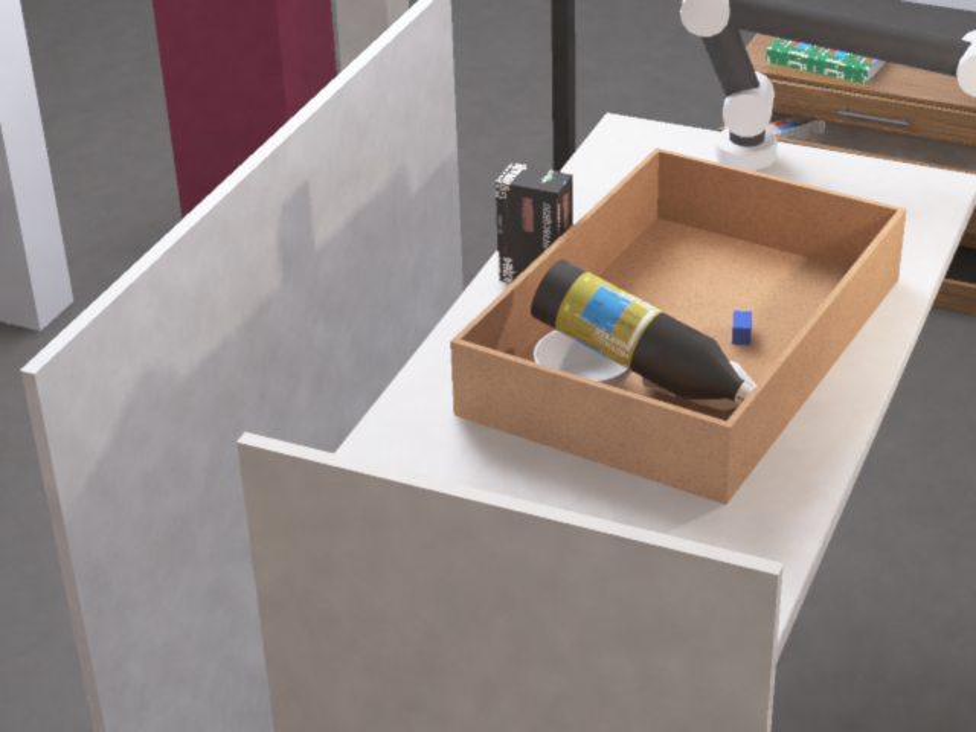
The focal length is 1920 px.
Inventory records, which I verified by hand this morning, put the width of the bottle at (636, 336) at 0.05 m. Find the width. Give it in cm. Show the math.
Physical size = 5.0 cm (as stated)
Answer: 5.0 cm
